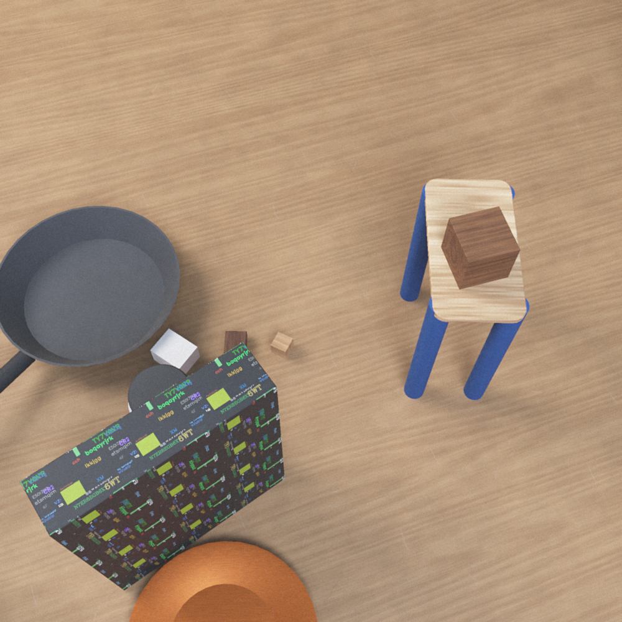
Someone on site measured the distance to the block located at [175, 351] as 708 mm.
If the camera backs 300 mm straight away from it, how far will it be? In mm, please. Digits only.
1008
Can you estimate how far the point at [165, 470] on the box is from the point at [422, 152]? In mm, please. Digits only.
500
